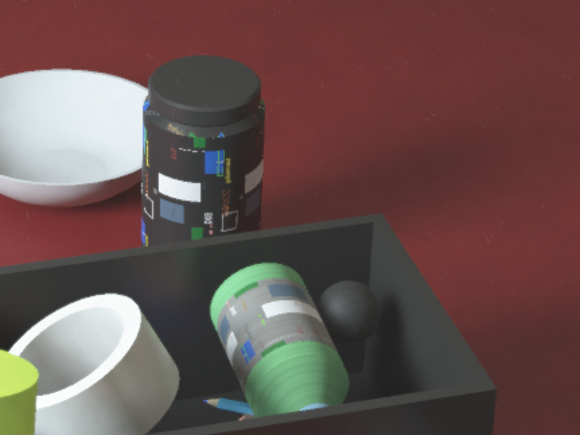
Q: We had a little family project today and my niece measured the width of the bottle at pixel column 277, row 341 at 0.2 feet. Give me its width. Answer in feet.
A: 0.2 feet.
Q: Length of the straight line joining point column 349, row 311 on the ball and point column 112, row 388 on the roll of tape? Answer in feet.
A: Roughly 0.7 feet.
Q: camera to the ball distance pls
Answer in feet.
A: Roughly 5.4 feet.
